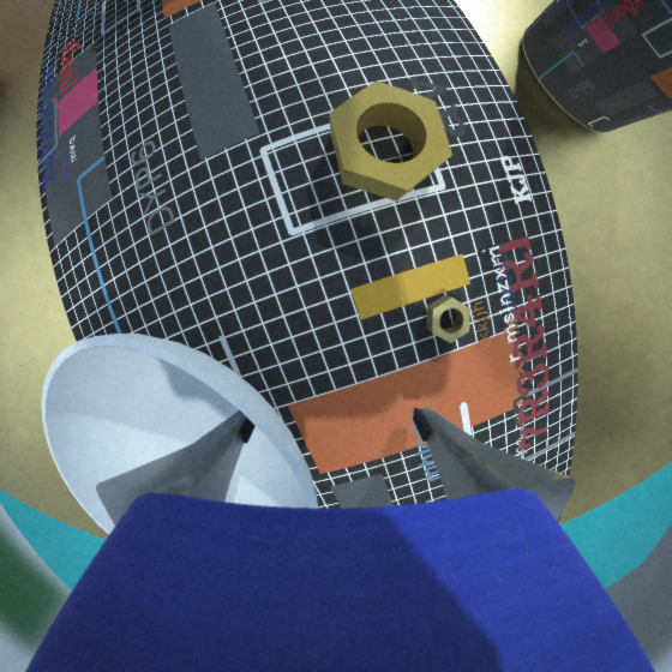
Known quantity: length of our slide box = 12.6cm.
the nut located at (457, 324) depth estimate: 11.7cm
